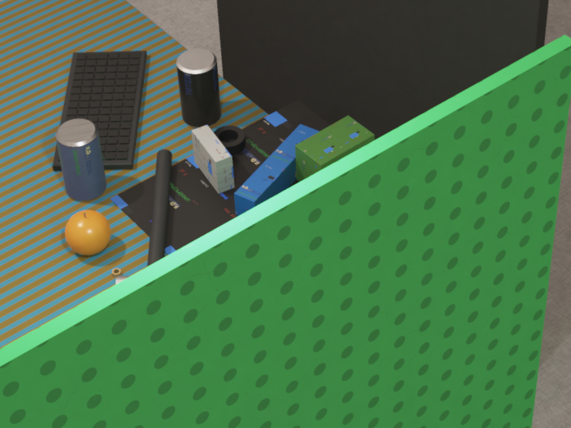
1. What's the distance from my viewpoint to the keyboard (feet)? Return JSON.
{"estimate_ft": 8.4}
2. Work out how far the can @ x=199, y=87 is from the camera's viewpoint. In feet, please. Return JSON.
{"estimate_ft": 8}
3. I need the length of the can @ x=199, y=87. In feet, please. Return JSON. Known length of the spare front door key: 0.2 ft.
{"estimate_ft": 0.4}
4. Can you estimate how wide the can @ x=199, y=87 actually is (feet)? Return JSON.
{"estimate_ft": 0.2}
